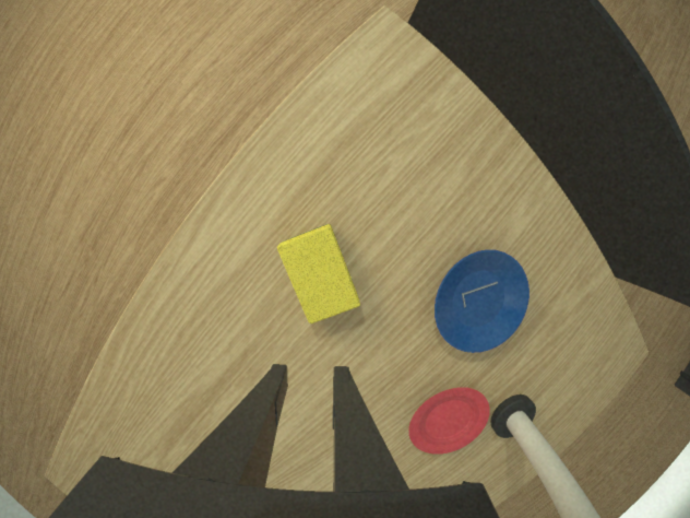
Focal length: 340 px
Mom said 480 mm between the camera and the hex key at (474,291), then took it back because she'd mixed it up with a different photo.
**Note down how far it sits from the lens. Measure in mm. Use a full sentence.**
The camera is separated from the hex key at (474,291) by 474 mm.

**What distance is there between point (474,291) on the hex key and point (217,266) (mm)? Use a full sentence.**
Between point (474,291) on the hex key and point (217,266), the distance is 372 mm.

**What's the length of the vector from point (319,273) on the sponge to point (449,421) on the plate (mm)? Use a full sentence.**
Point (319,273) on the sponge and point (449,421) on the plate are 349 mm apart.

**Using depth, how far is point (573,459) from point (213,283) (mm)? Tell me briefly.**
The distance from point (573,459) to point (213,283) is 2657 mm.

